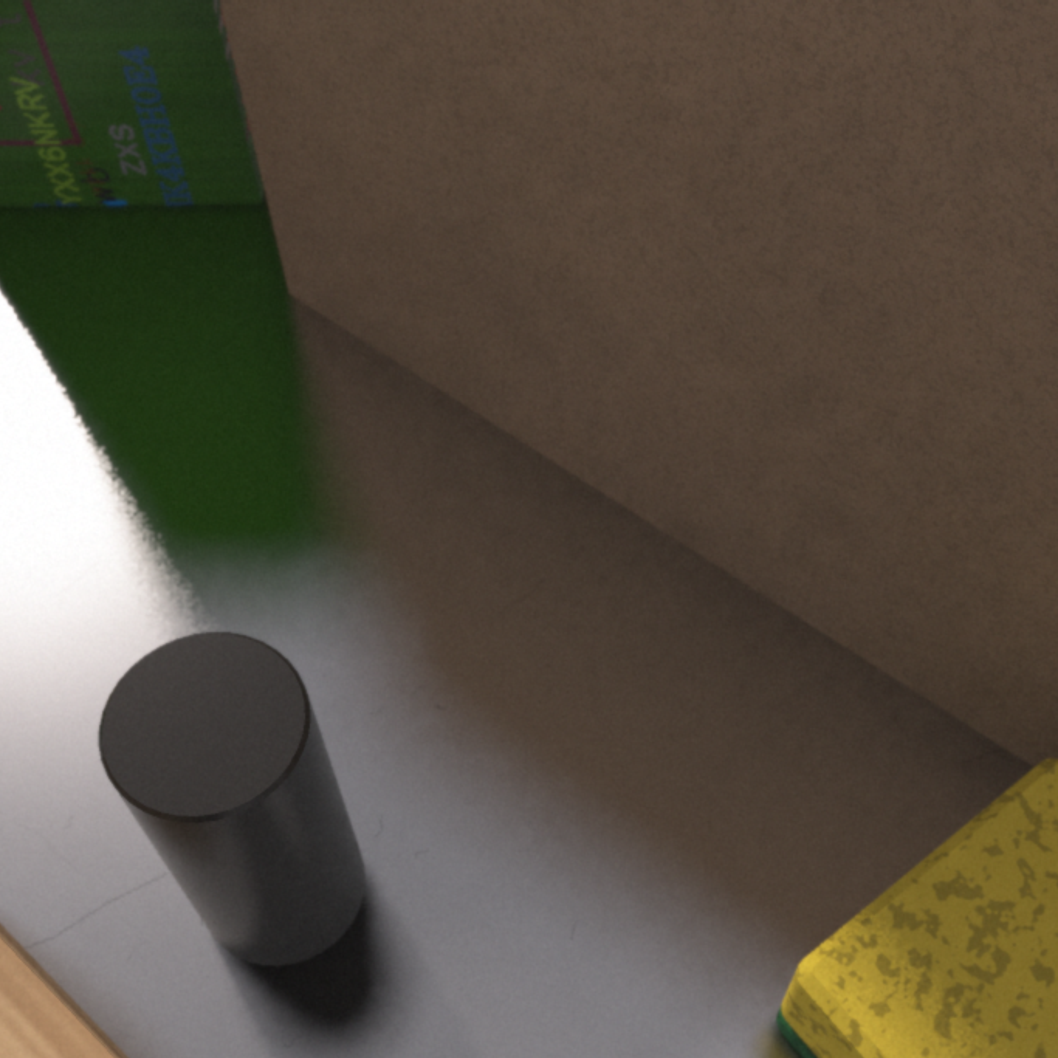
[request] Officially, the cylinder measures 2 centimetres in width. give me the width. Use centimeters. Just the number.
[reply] 2
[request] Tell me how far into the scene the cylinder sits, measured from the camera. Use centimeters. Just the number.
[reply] 14.6
